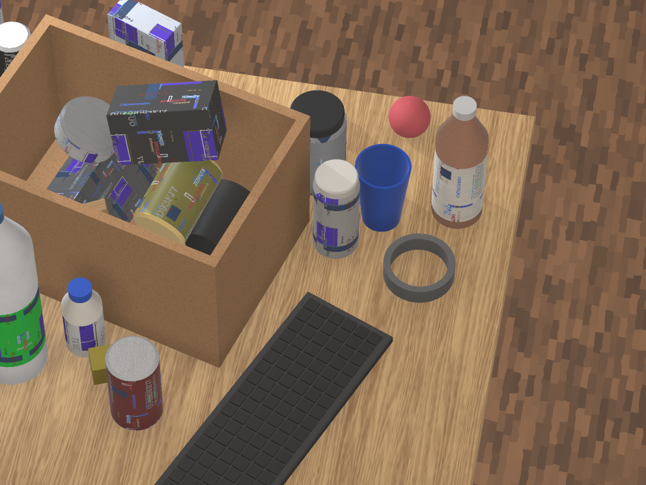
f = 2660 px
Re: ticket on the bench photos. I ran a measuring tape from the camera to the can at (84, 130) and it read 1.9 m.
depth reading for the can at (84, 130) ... 1.9 m
